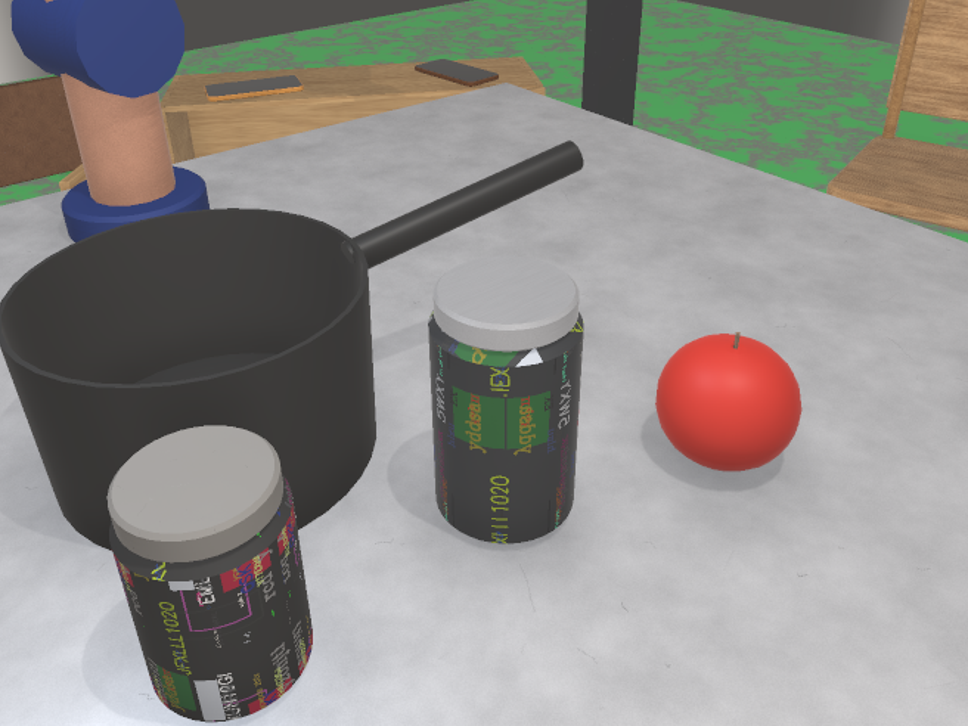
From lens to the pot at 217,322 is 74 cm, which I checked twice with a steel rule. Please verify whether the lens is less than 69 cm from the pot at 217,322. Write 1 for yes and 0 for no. 0
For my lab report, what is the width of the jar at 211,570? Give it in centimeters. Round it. 8 cm wide.
